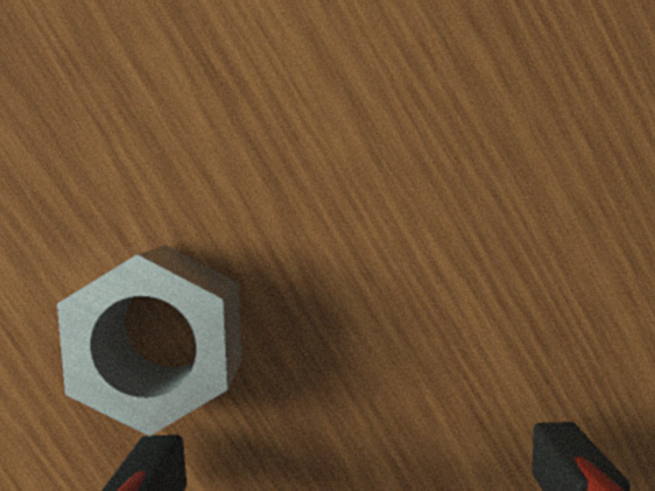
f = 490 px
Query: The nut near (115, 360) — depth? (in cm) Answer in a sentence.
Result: Its depth is about 10.7 cm.
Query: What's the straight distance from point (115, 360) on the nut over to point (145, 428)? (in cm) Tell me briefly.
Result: Approximately 1.6 cm.
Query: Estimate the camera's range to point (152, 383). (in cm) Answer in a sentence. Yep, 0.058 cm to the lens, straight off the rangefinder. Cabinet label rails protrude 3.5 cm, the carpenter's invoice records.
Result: 0.058 cm can't be right. It looks like about 10.7 cm.
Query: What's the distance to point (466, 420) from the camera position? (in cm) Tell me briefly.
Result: 11.8 cm from the camera.
